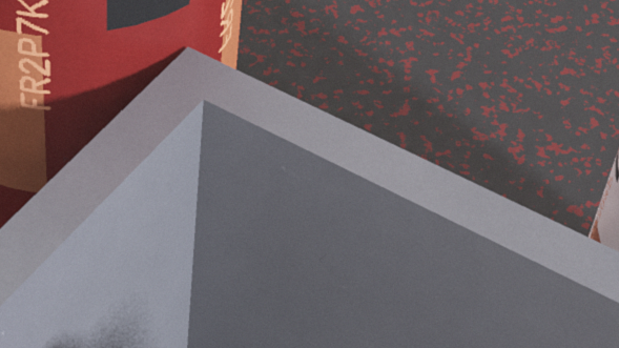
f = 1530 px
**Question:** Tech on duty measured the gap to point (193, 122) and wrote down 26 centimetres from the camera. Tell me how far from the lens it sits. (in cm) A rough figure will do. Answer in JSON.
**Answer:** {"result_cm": 26}

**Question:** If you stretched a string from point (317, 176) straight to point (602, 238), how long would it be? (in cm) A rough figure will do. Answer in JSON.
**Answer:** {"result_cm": 7}

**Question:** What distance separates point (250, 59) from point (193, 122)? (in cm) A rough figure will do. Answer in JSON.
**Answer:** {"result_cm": 12}

